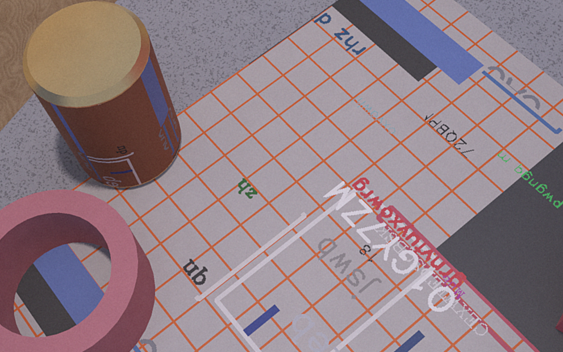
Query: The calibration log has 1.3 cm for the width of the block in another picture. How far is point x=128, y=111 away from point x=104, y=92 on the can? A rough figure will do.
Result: It's about 2 cm.
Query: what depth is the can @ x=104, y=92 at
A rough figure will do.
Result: I'd estimate 41 cm.
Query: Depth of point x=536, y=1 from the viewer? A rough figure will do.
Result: It's roughly 55 cm from the lens.
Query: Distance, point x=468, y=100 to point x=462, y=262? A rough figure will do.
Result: Approximately 12 cm.
